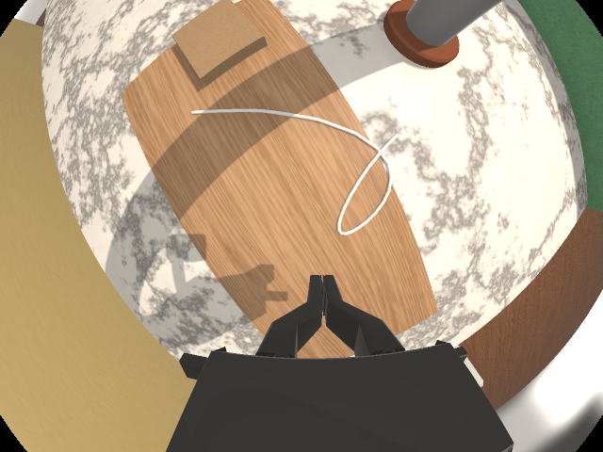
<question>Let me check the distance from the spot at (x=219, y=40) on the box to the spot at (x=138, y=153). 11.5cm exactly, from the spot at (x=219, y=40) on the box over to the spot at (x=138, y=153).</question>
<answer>11.5cm</answer>
